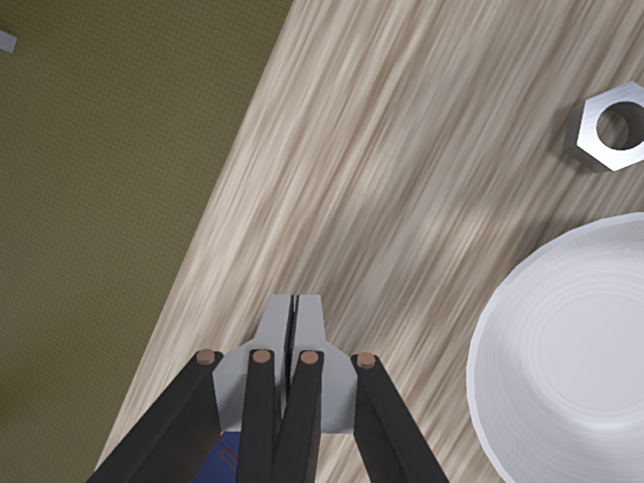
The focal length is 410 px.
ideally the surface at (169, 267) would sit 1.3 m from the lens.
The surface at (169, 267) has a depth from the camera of 1.25 m.
